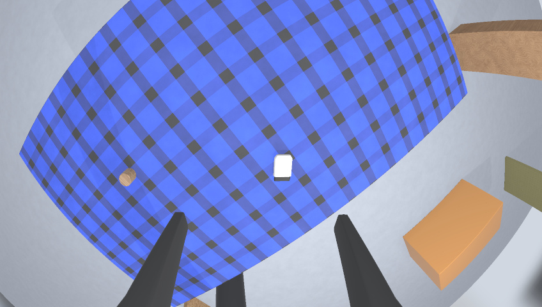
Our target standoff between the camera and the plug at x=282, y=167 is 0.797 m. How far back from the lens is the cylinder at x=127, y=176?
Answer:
approx. 0.343 m
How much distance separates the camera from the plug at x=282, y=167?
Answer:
approx. 0.402 m
